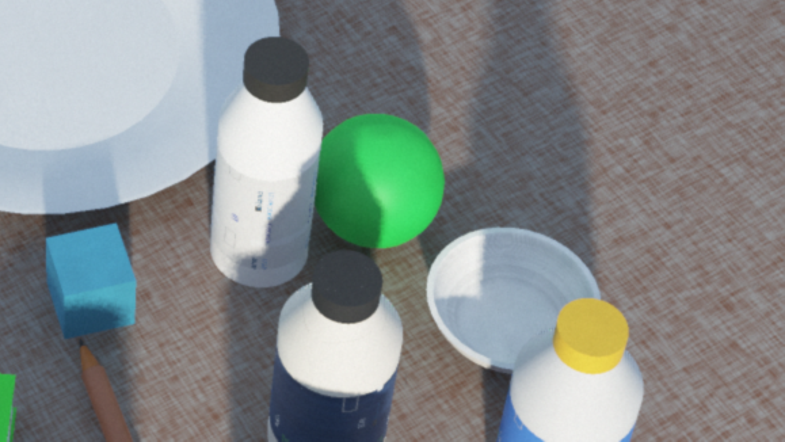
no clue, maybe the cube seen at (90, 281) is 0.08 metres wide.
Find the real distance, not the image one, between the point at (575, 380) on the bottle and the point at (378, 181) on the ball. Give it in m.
0.169 metres
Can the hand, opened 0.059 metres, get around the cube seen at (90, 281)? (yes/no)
yes
